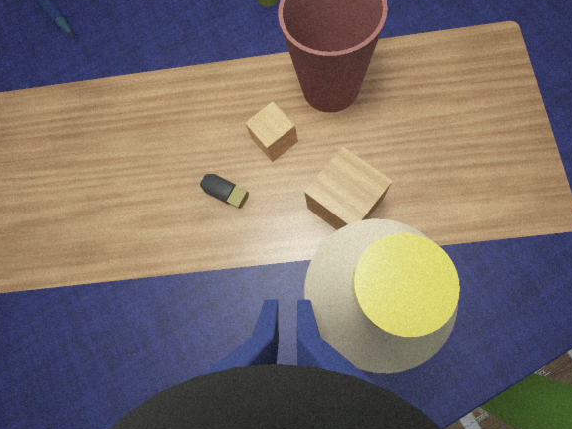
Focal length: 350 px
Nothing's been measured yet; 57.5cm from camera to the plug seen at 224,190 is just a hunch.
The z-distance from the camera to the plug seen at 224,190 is 29.6cm.
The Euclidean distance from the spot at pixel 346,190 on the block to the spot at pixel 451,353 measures 14.5cm.
